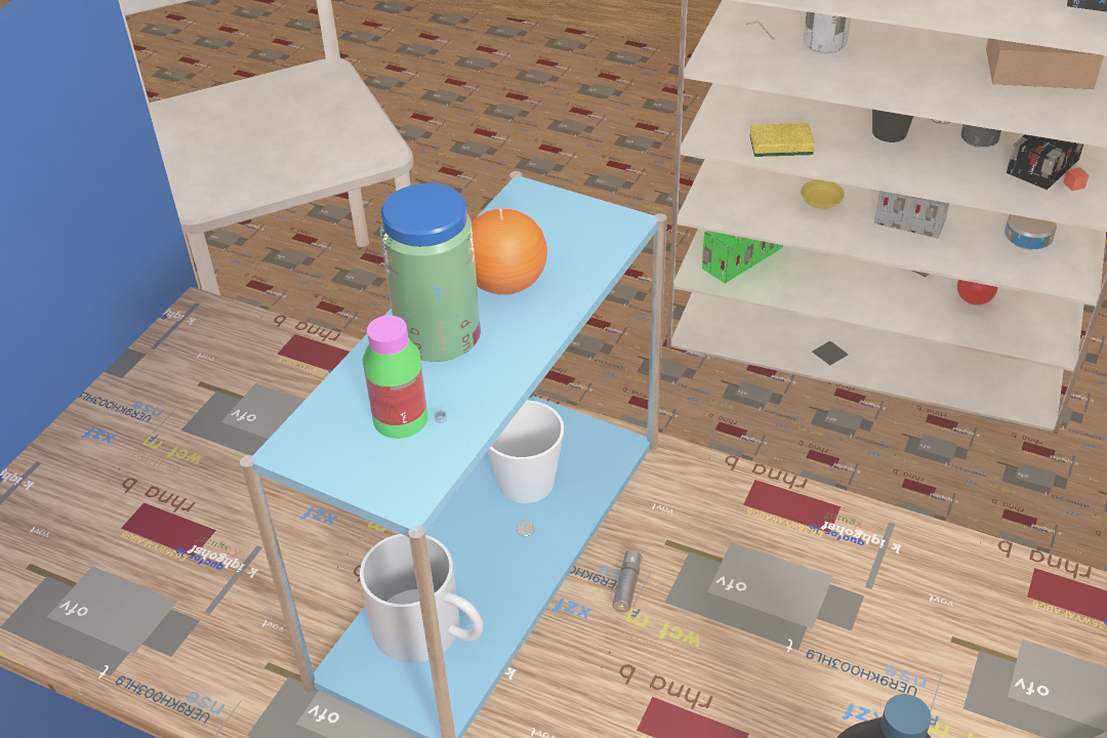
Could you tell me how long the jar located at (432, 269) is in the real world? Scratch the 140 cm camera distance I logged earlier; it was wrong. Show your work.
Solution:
Depth: about 107.1 cm
Opposite edges: (419, 183), (444, 360)
Apparent size = sqrt((444 - 419)^2 + (360 - 183)^2) = 179 px
Focal length: about 1320 px
Actual size = depth * apparent size / focal length = 107.1 * 179 / 1320 = 14.5 cm
